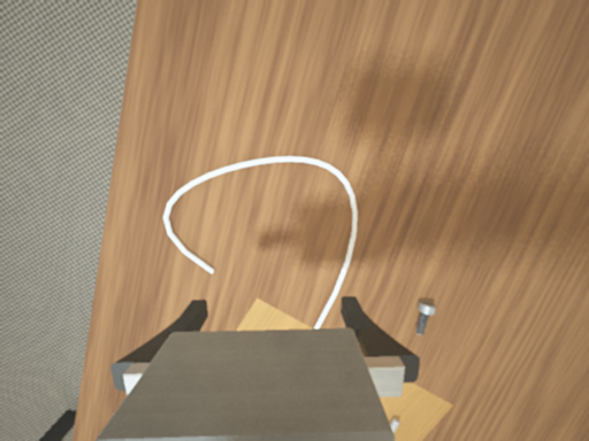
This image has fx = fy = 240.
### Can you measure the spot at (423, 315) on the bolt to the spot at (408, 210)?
~10.3cm

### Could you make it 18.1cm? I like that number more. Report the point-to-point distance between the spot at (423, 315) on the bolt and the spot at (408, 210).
The distance is about 10.3cm.

